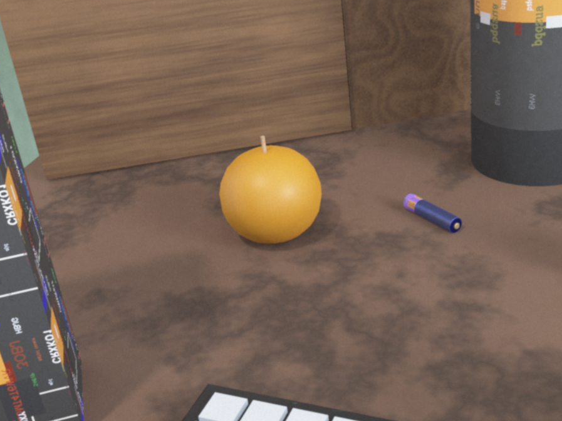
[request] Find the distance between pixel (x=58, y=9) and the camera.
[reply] Around 56.5cm
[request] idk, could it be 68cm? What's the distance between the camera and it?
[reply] Around 56.5cm
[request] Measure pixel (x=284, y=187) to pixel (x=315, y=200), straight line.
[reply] Around 2.5cm
